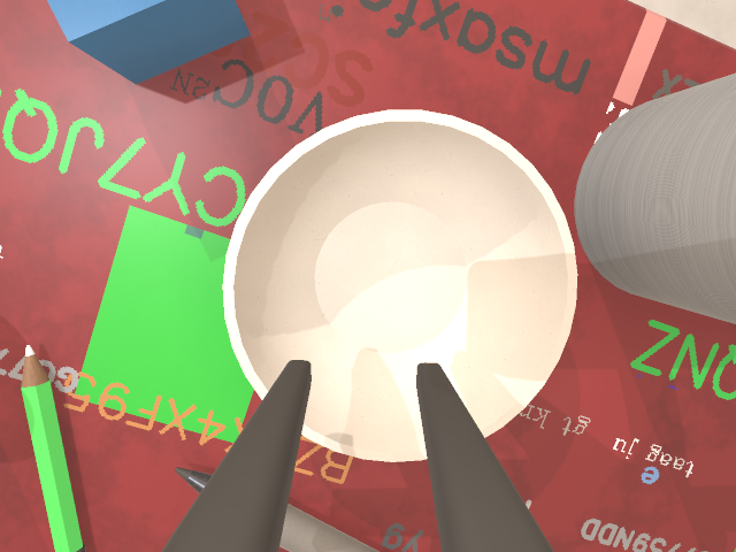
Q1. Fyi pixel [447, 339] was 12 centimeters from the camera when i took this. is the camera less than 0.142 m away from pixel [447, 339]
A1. yes

